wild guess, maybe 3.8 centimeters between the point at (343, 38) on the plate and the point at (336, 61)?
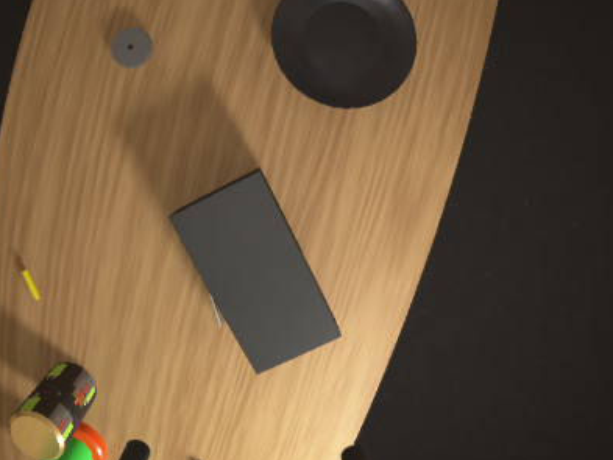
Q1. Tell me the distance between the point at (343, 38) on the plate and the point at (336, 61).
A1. I'd say 2.7 centimeters.

